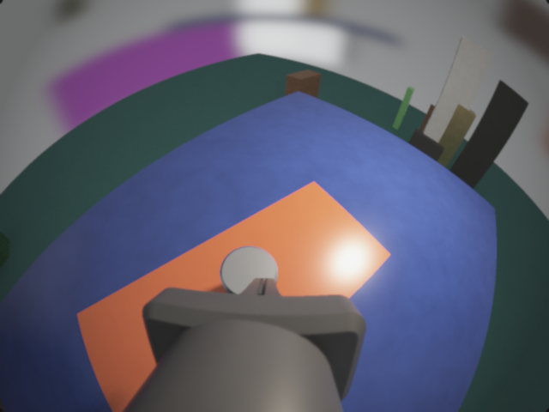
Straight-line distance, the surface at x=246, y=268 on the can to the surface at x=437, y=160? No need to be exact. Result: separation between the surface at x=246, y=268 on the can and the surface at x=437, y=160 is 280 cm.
280 cm.
